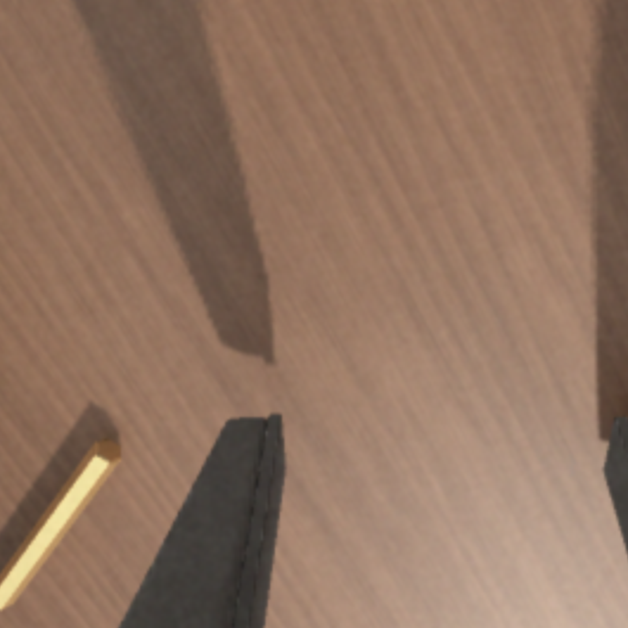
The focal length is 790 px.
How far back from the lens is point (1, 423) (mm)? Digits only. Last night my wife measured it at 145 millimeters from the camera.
145

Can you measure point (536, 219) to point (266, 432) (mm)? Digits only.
49

